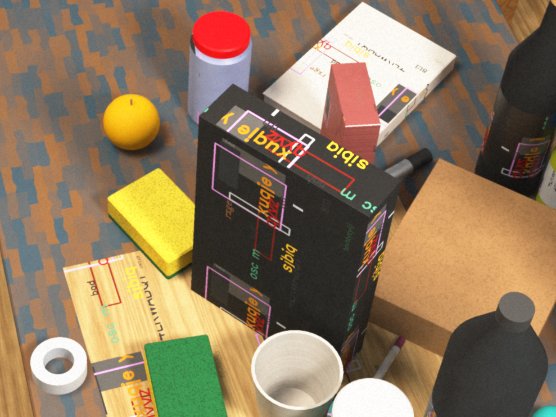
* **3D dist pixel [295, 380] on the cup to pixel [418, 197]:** 26 centimetres
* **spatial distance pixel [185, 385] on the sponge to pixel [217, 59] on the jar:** 38 centimetres
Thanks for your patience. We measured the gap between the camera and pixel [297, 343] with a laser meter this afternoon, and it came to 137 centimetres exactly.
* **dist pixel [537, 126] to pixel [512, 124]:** 3 centimetres
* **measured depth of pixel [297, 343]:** 137 centimetres
